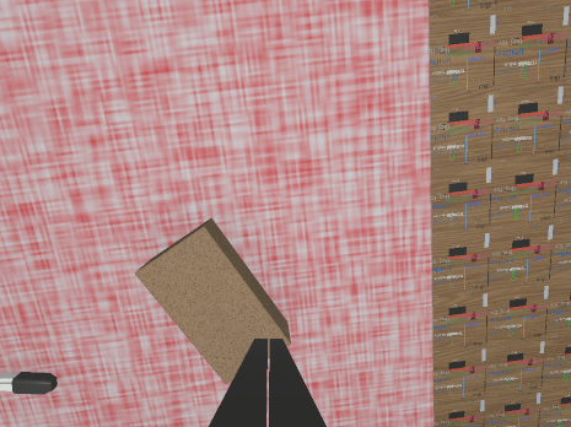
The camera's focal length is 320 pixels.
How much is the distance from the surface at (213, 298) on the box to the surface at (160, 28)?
7.3 in
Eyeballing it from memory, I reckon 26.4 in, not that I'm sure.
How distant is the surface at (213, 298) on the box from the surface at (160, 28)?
7.3 in
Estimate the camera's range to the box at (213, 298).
8.6 in
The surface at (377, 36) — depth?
9.2 in
